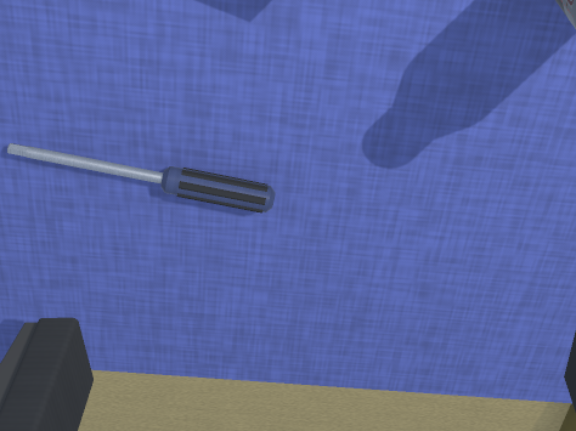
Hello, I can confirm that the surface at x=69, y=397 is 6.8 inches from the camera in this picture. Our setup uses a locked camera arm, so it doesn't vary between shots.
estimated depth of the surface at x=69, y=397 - 6.8 inches
